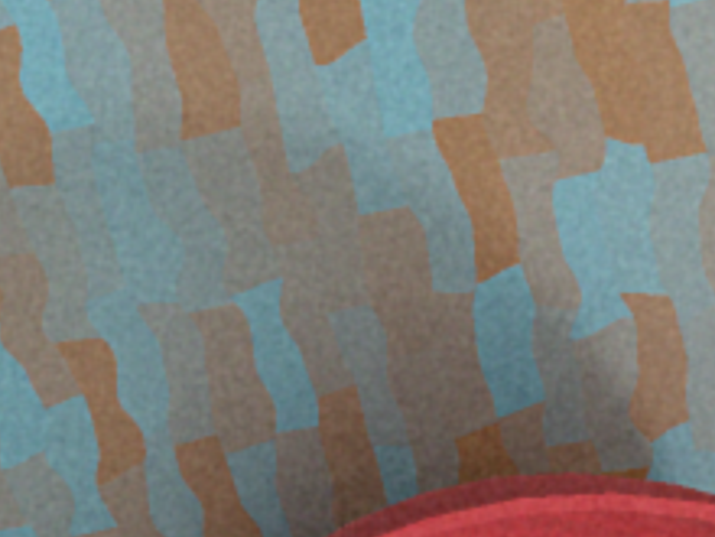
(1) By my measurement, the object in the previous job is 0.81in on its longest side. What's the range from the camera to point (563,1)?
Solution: 9.5in
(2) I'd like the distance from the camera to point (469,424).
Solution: 10.3in
